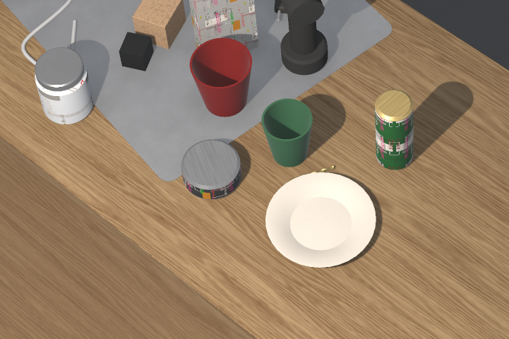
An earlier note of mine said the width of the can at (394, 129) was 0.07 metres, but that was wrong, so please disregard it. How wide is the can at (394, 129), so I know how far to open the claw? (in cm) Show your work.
Depth ~ 256.2 cm
Endpoints: (375, 129), (412, 129)
Size in pixels = 412 - 375 = 37 px
Focal length ~ 1840 px
Real size = depth * size in pixels / focal length = 256.2 * 37 / 1840 = 5.2 cm
